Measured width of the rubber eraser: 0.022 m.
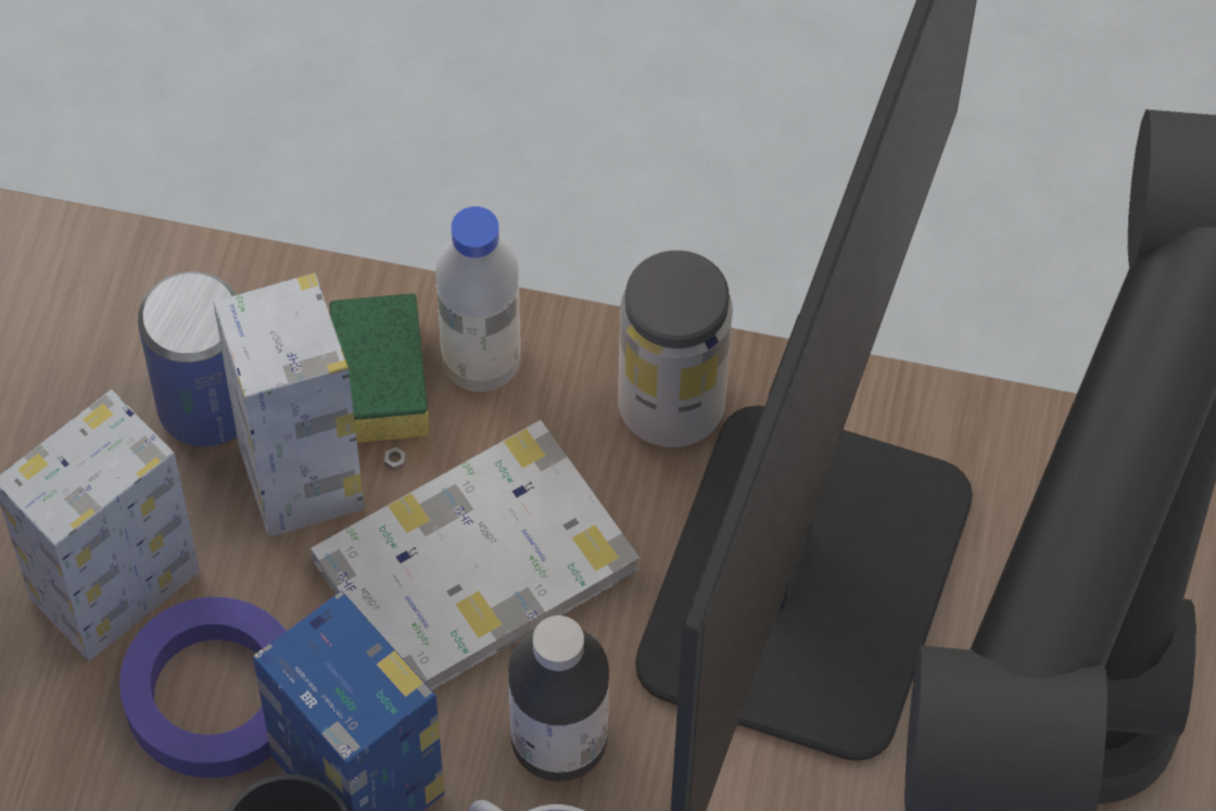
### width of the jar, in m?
Probably around 0.07 m.

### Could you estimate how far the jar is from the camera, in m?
Its depth is about 2.16 m.

